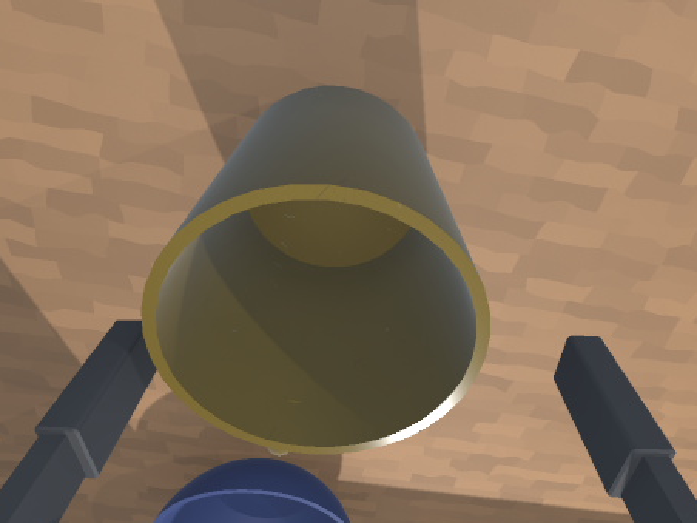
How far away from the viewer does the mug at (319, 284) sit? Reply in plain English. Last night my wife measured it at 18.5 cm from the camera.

18.5 cm.

